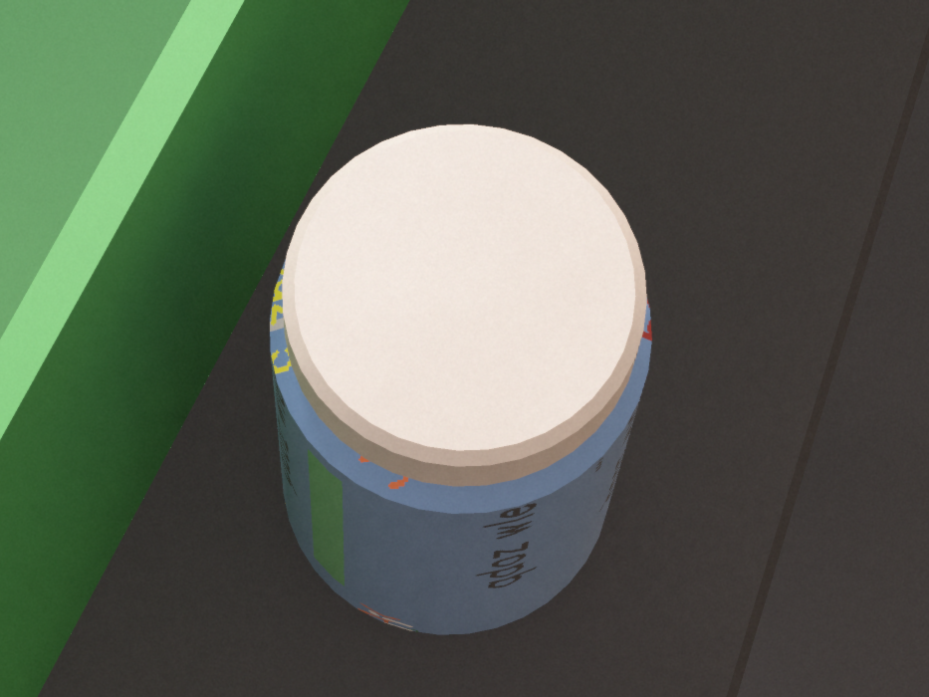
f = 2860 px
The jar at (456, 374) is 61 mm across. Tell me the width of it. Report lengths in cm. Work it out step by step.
Physical size ≈ 6.1 cm (as stated)
No estimate is needed, so the answer is 6.1 cm.
